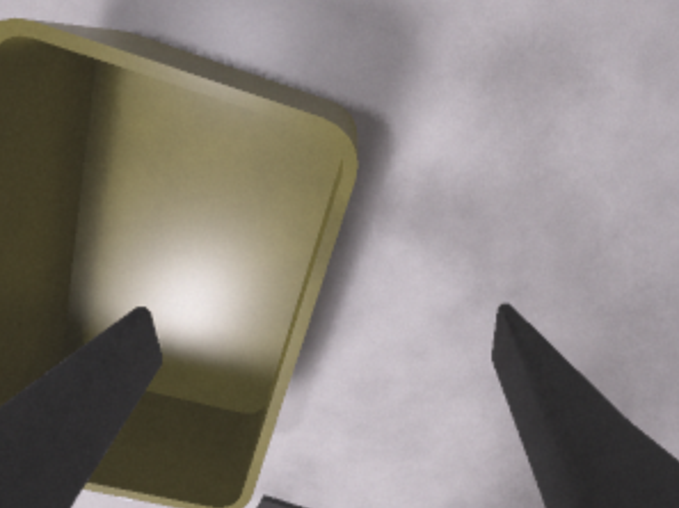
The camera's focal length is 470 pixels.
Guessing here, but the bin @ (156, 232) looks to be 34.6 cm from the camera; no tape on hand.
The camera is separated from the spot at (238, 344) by 30.3 cm.
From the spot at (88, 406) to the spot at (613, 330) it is 31 cm.
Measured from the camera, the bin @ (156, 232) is 27.6 cm away.
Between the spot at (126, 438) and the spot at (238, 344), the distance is 7.9 cm.
